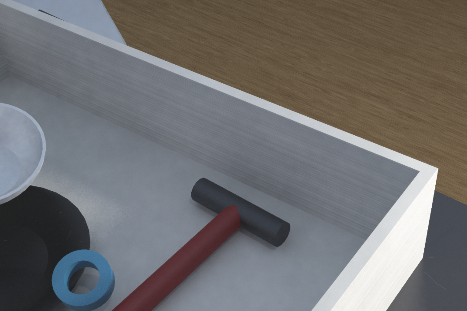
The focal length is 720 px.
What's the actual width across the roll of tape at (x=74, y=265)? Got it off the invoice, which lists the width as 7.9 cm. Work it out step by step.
Real span = 7.9 cm (your figure)
So the width is 7.9 cm.
